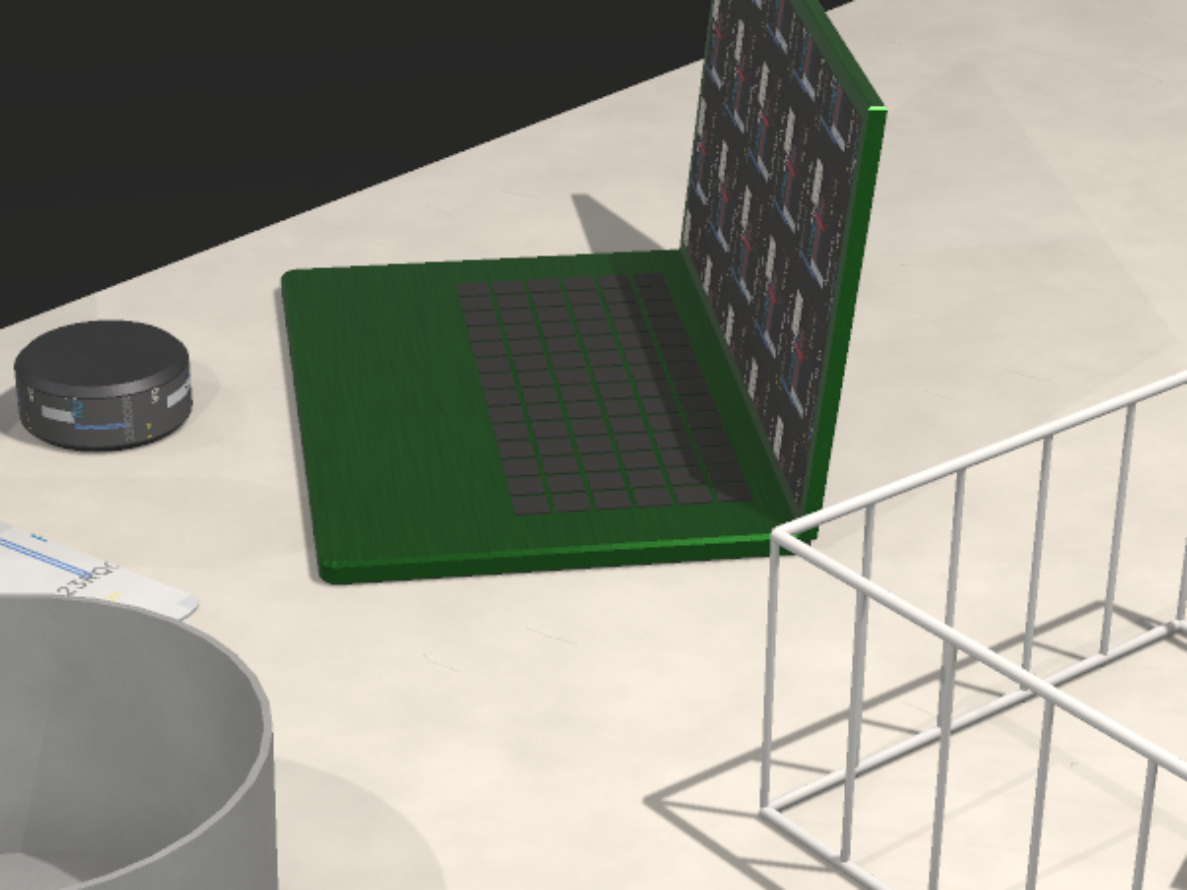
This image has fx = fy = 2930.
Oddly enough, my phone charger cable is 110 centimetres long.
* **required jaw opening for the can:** 8 centimetres
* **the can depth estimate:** 141 centimetres
